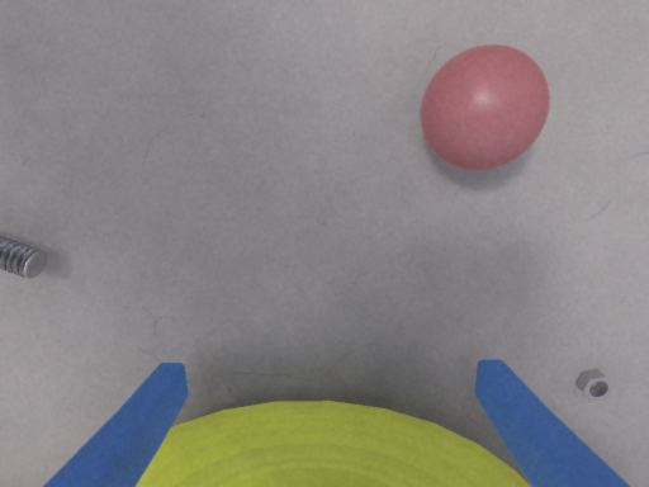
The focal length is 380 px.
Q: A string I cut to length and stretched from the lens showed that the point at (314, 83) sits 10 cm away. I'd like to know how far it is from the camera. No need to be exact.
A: 10 cm.
